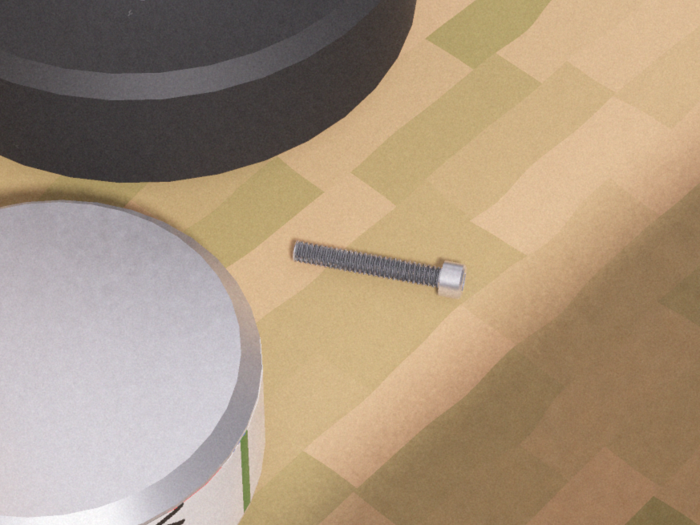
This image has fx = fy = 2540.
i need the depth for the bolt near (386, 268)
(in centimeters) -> 54.7
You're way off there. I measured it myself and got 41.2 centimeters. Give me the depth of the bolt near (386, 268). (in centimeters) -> 41.2
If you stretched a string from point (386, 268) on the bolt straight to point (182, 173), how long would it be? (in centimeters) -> 3.9
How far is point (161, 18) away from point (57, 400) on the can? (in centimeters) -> 7.8
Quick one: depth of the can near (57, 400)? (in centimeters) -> 36.7
